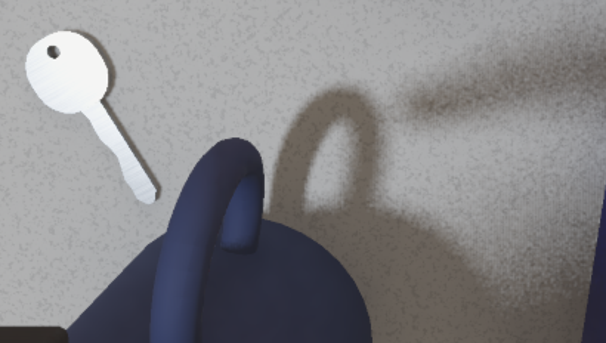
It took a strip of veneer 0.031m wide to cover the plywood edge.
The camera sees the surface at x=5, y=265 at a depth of 0.256m.
